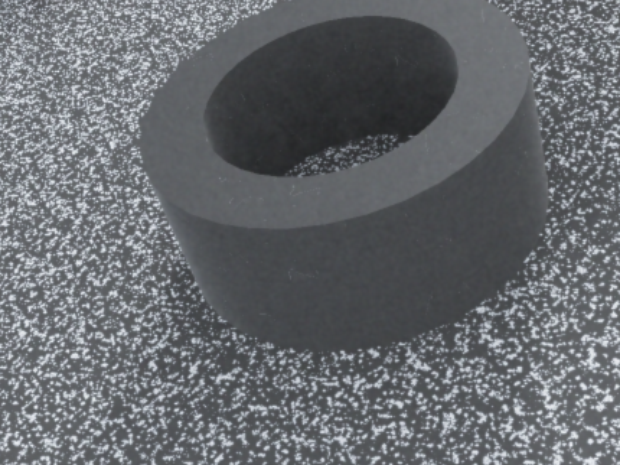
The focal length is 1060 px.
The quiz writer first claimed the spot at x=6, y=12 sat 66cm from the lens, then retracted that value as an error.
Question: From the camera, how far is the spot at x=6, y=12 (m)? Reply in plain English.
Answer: I'd estimate 0.509 m.

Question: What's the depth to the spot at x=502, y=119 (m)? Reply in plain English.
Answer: Approximately 0.276 m.

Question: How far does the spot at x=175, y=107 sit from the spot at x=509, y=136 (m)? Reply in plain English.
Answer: Just about 0.103 m.

